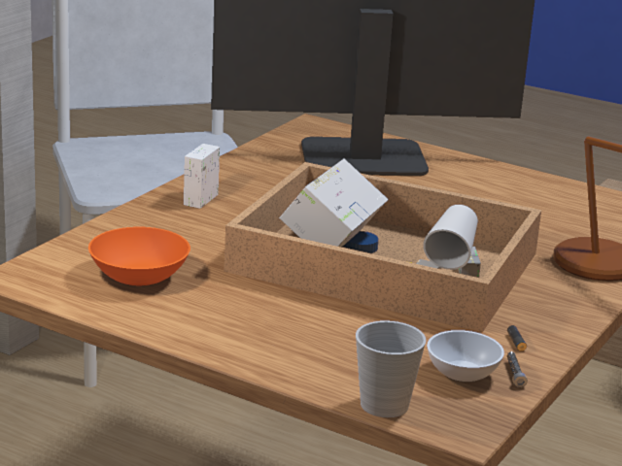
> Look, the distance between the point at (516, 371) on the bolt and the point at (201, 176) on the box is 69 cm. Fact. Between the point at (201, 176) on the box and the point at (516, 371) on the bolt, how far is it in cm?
69 centimetres
